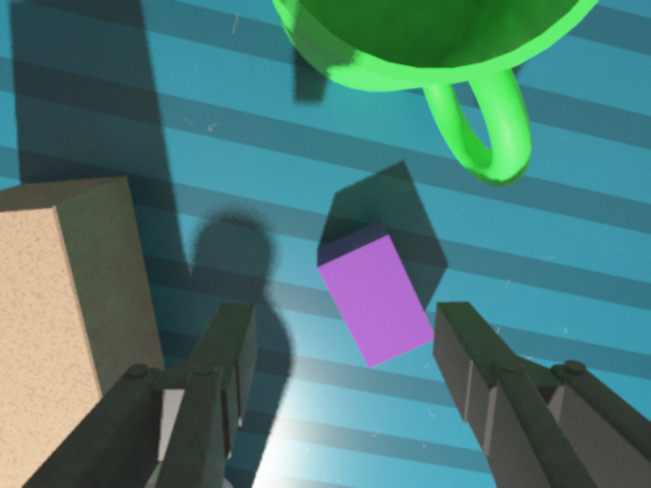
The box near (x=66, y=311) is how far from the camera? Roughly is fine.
0.16 m
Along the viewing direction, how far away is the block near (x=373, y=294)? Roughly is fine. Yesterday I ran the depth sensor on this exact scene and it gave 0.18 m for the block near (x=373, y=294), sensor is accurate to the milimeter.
0.18 m
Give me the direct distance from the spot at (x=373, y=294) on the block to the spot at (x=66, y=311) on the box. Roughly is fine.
0.1 m
